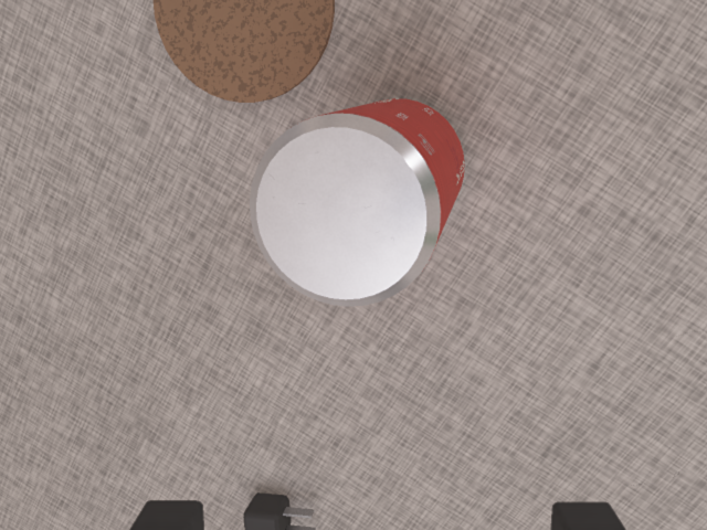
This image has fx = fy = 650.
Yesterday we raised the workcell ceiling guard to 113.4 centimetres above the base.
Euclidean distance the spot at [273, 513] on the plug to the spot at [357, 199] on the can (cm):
24.4
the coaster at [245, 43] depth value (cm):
32.5
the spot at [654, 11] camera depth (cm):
28.4
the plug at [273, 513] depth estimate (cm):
38.3
